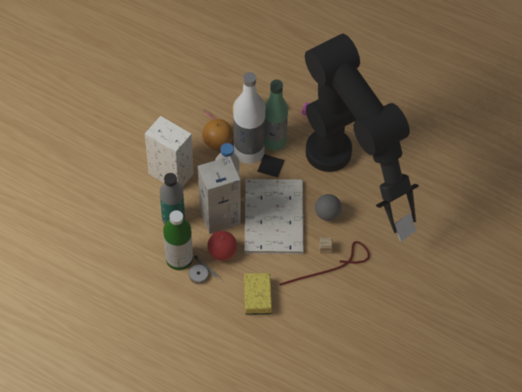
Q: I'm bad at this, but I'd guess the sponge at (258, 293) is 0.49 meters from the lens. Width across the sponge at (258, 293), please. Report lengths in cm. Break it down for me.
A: Depth: about 331.1 cm
Edges: (244, 294), (270, 293)
Apparent size = sqrt((270 - 244)^2 + (294 - 293)^2) = 26 px
Focal length: about 1430 px
Actual size = depth * apparent size / focal length = 331.1 * 26 / 1430 = 6.0 cm
